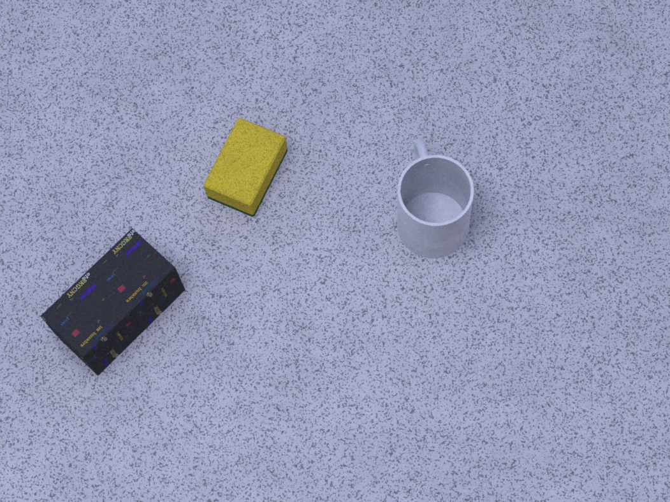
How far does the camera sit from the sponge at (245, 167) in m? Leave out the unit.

1.53

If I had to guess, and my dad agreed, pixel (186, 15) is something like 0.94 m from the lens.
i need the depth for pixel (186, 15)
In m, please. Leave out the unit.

1.63

